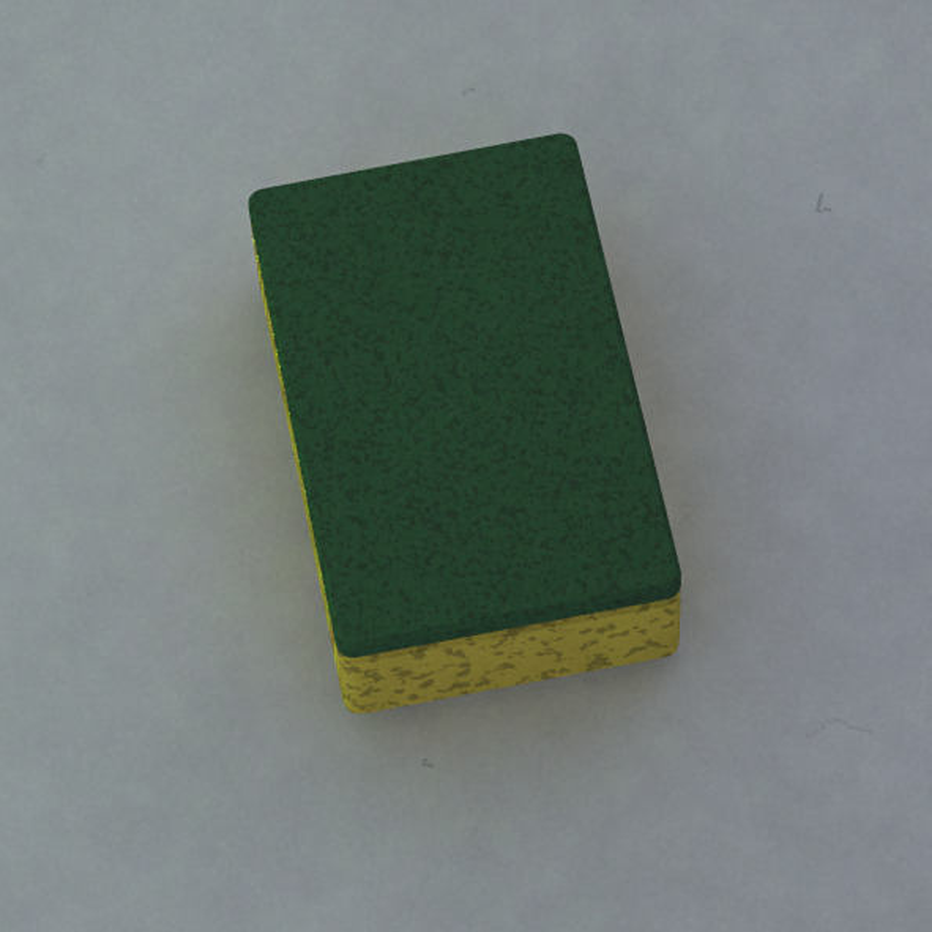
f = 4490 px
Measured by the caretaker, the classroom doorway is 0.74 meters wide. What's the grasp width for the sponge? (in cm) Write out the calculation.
Depth ~ 84.6 cm
Edge pixels: (294, 456), (635, 388)
Size in the image = sqrt((635 - 294)**2 + (456 - 388)**2) = 348 px
True size = depth * size in the image / focal length = 84.6 * 348 / 4490 = 6.6 cm
